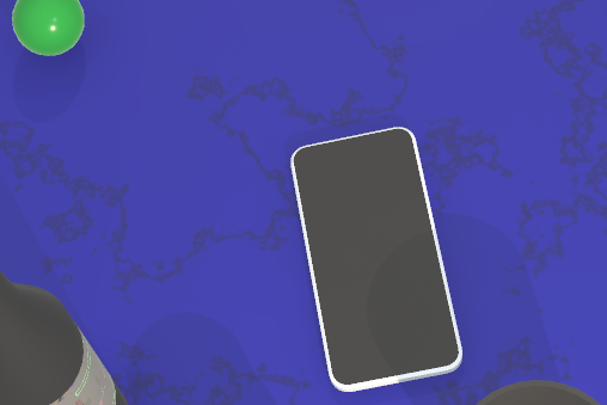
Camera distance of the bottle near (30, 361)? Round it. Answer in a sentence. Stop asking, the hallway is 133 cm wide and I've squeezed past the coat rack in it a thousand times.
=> I'd say 80 cm.
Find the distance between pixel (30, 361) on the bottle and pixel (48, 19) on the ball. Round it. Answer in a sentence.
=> The distance is about 29 cm.
